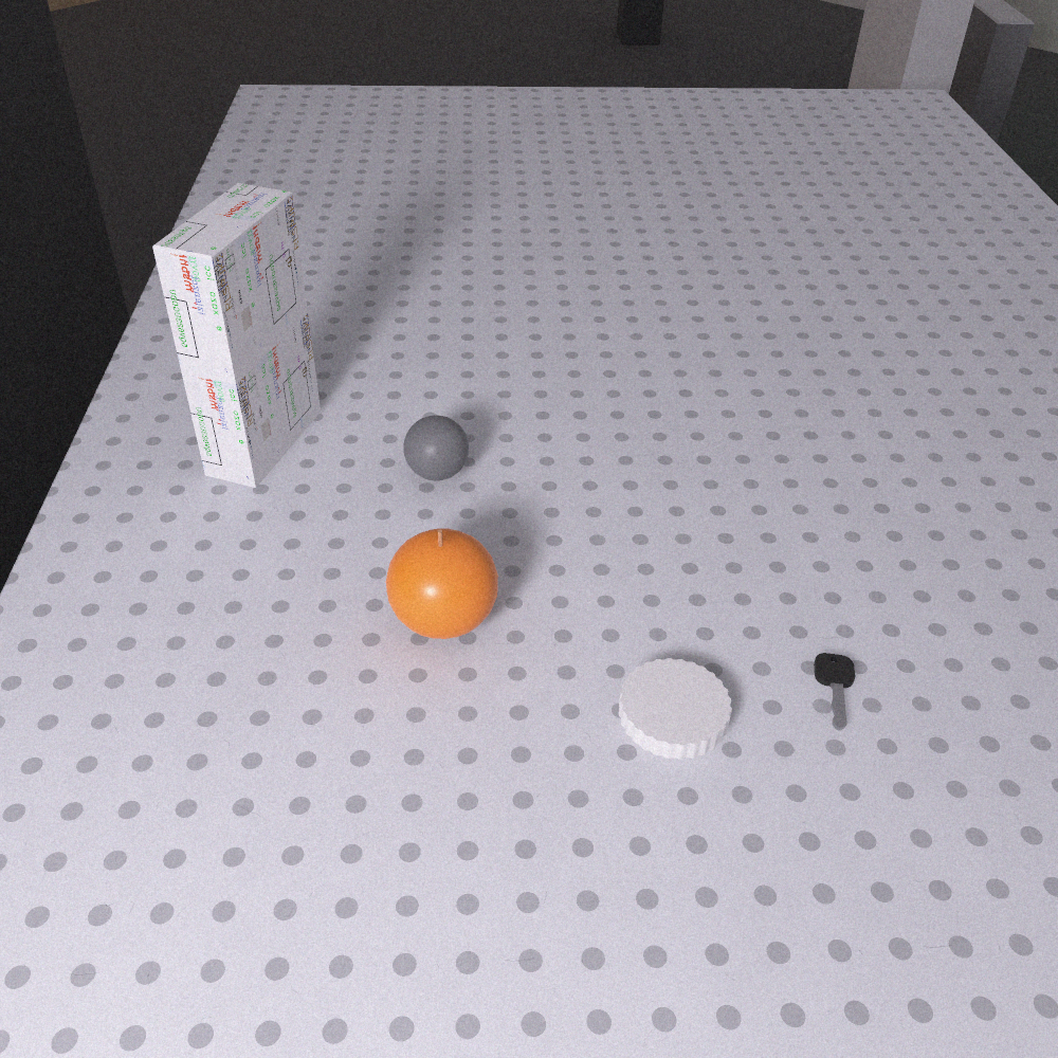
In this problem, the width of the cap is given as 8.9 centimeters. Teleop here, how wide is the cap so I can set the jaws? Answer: 8.9 centimeters
